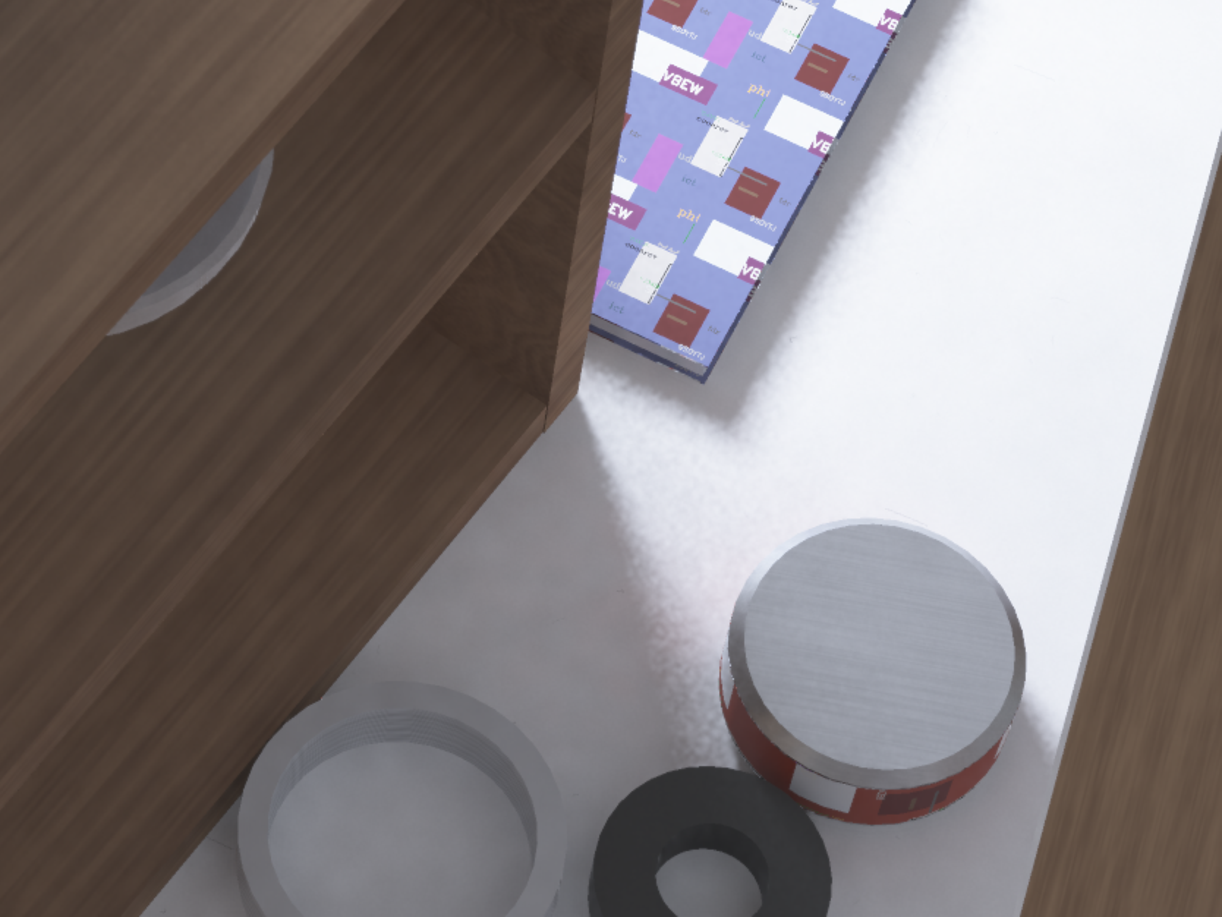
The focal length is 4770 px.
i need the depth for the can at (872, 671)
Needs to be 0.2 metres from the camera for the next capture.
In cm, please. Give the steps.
Physical size ≈ 8.4 cm
Edge pixels: (726, 635), (1018, 708)
Size in pixels = sqrt((1018 - 726)^2 + (708 - 635)^2) = 301 px
Depth = focal length * physical size / size in pixels = 4770 * 8.4 / 301 = 133.1 cm
